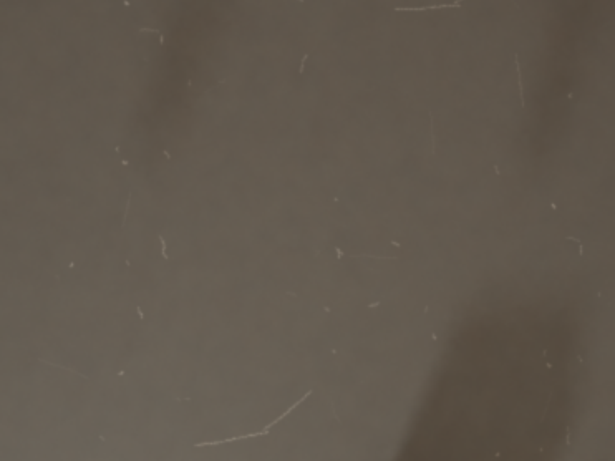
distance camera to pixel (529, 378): 6.7 inches
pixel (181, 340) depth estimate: 6.2 inches
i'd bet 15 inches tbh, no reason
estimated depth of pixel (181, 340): 6.2 inches
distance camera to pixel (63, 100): 6.1 inches
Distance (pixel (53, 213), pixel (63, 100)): 1.4 inches
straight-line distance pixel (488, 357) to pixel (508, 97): 3.4 inches
